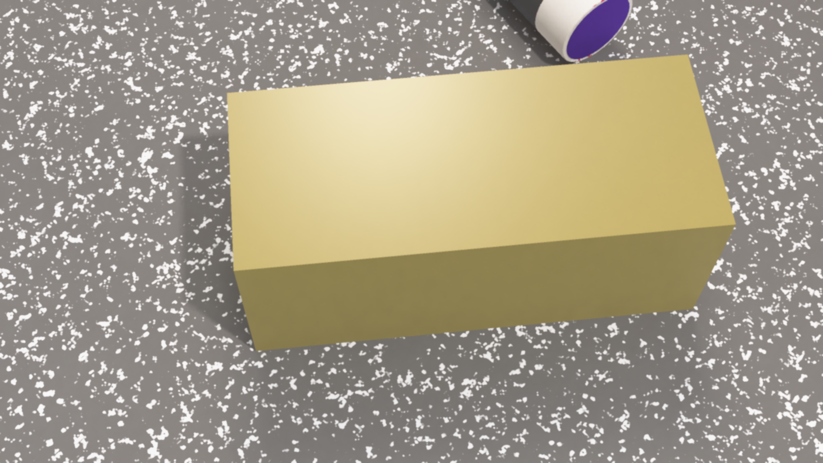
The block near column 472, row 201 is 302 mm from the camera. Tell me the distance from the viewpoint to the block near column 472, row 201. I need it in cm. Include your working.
Distance = 30.2 cm (your figure)
So the depth is 30.2 cm.
